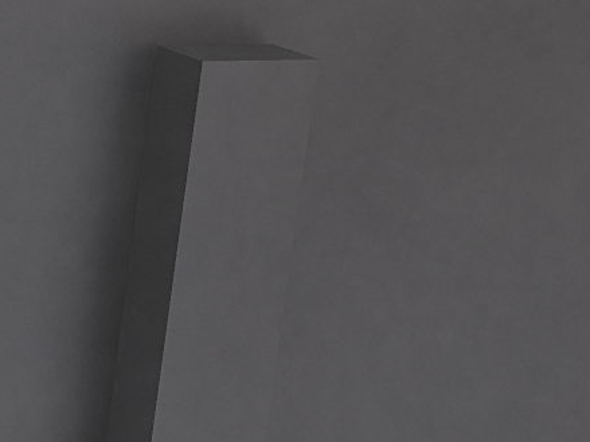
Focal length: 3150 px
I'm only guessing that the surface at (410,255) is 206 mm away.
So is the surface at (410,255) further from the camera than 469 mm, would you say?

yes

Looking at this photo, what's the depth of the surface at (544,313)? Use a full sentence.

Relative to the camera, the surface at (544,313) sits at a depth of 1290 mm.

